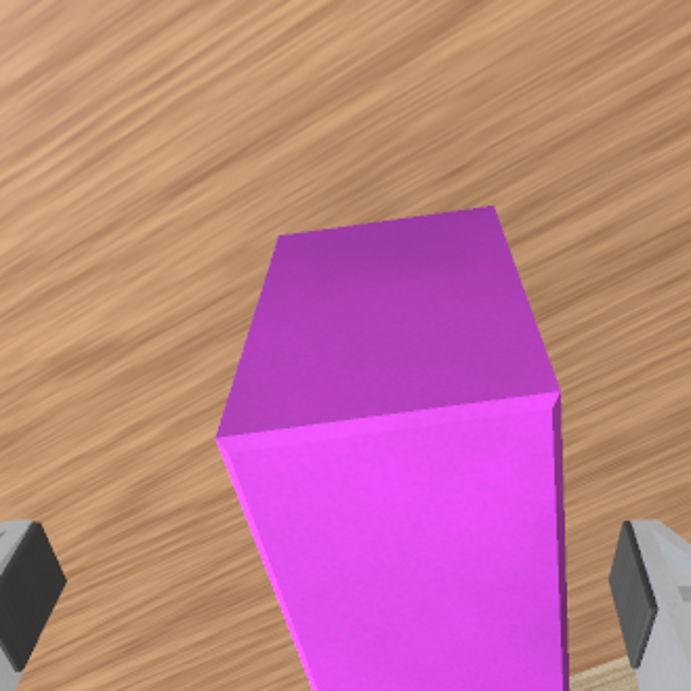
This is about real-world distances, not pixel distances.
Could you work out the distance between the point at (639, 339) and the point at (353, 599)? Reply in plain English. Straight-line distance, the point at (639, 339) to the point at (353, 599): 3.4 inches.
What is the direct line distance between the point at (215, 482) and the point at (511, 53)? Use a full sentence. The 3D distance between the point at (215, 482) and the point at (511, 53) comes to 4.5 inches.
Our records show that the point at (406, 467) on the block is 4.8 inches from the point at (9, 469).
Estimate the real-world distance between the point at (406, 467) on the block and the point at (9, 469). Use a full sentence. In the real scene, the point at (406, 467) on the block and the point at (9, 469) are separated by 4.8 inches, point to point.
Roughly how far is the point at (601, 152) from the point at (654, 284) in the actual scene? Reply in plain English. Straight-line distance, the point at (601, 152) to the point at (654, 284): 1.2 inches.
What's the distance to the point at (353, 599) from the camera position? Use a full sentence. In camera coordinates, the point at (353, 599) has a depth of 3.9 inches.
